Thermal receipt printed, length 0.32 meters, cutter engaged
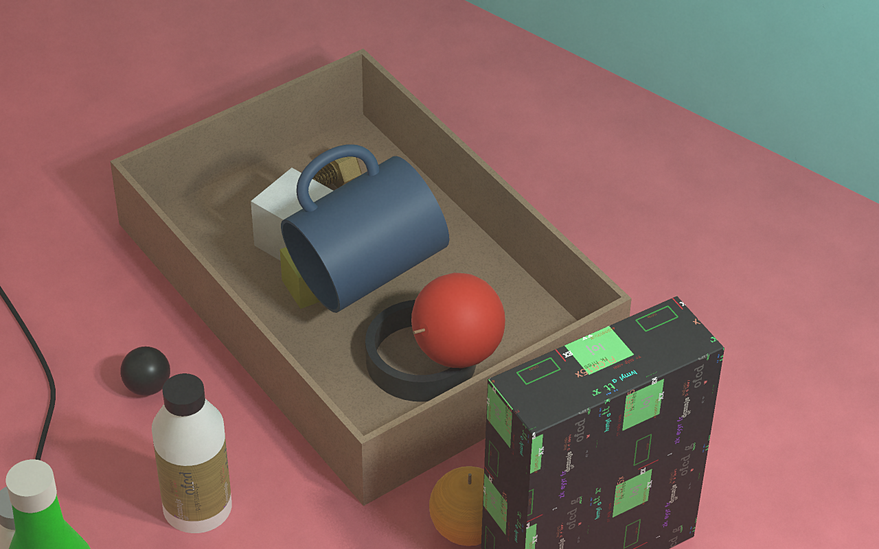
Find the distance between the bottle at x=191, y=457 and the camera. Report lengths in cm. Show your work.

Real size ≈ 5.2 cm
Edges: (155, 457), (226, 448)
Size in pixels = √((226 − 155)² + (457 − 448)²) = 72 px
Focal length ≈ 2060 px
Distance = focal length × real size ÷ size in pixels = 2060 × 5.2 ÷ 72 = 148.8 cm
